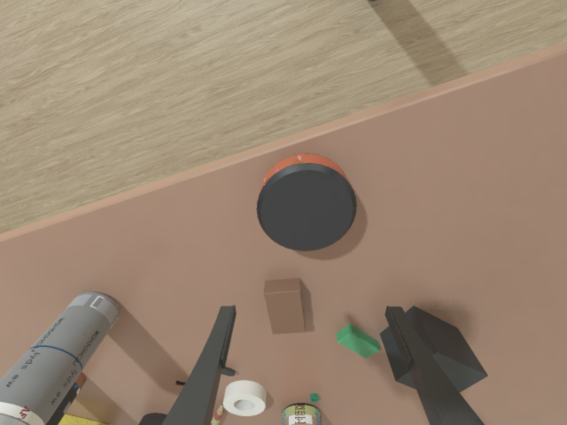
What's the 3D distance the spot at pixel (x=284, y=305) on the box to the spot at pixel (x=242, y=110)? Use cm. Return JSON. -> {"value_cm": 98.1}
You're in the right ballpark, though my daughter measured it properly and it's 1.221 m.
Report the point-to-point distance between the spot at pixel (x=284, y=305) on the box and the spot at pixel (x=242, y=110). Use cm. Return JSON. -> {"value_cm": 122.1}
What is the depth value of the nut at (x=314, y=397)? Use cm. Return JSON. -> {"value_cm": 51.6}
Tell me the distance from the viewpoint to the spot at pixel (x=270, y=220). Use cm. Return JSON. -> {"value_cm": 28.5}
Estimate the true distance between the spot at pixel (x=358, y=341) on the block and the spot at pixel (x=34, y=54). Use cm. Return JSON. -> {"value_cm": 182.5}
